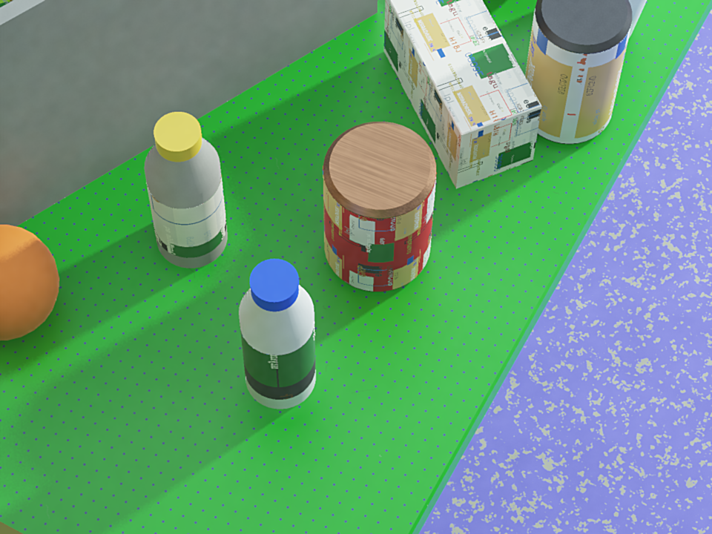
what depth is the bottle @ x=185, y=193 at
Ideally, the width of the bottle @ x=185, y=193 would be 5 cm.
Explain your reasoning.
True span ≈ 4.9 cm
Opposite edges: (148, 195), (221, 184)
Span in the image = √((221 − 148)² + (195 − 184)²) = 74 px
Focal length ≈ 1940 px
Distance from the camera = focal length × true span ÷ span in the image = 1940 × 4.9 ÷ 74 = 128.5 cm
